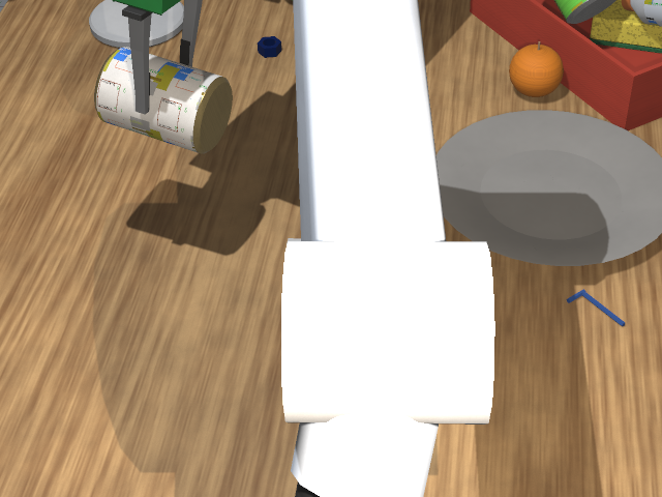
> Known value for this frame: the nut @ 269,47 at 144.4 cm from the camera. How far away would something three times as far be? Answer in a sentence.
Going by the figure you gave, it's 433.2 cm.
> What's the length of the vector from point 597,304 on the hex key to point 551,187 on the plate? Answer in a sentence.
I get 17.4 cm.
